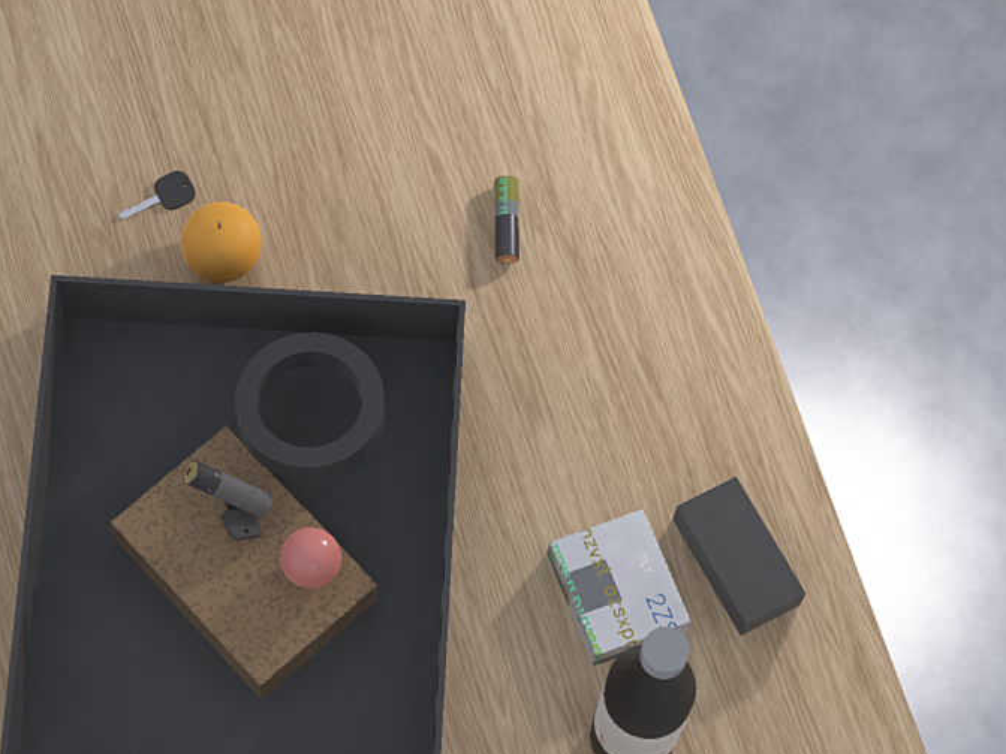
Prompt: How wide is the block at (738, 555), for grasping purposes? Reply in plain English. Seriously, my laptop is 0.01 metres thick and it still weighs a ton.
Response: About 0.06 metres across.

